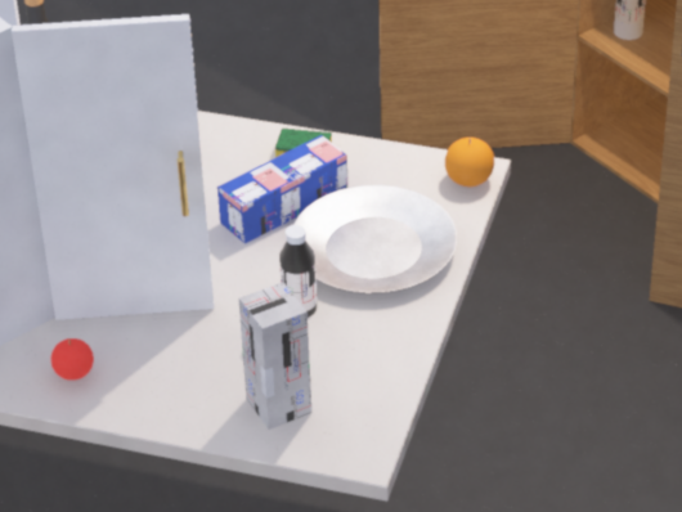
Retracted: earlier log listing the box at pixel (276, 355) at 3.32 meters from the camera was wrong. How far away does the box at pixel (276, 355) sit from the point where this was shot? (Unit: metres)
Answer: Around 2.94 meters.
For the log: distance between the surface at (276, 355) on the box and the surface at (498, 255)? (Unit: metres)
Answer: Around 1.46 meters.
